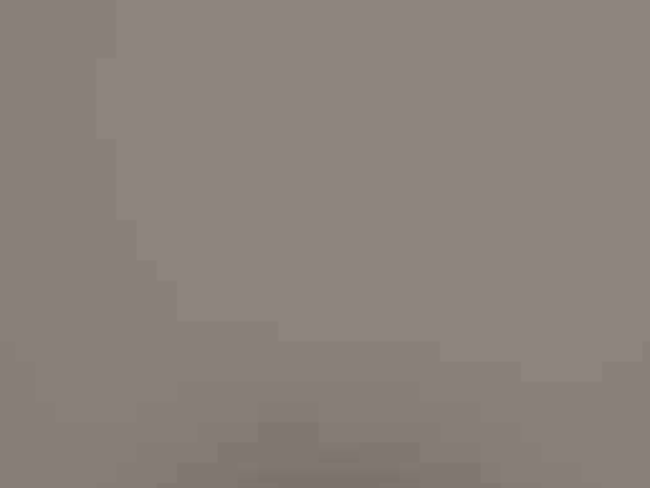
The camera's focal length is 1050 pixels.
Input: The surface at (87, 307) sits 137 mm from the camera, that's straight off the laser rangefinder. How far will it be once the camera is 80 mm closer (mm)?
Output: 57 mm
